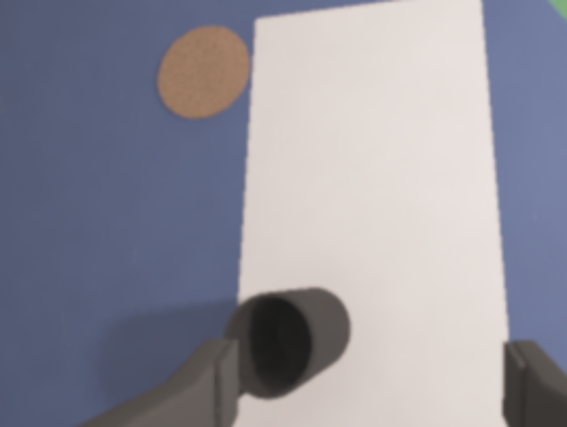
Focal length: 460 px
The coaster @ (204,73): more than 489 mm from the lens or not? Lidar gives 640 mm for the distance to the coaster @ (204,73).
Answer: Yes.
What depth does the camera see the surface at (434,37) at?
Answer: 523 mm.
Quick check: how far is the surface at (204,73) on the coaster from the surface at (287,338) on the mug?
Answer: 362 mm.
